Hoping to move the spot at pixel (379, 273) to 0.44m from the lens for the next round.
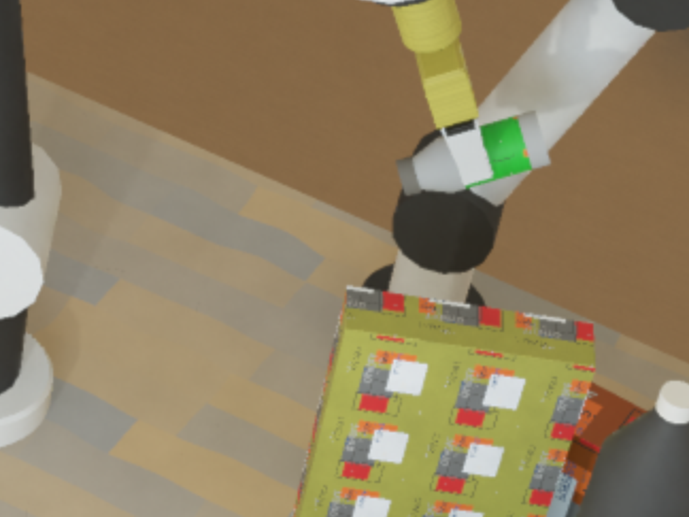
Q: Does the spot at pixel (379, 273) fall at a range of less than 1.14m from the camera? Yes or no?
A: no
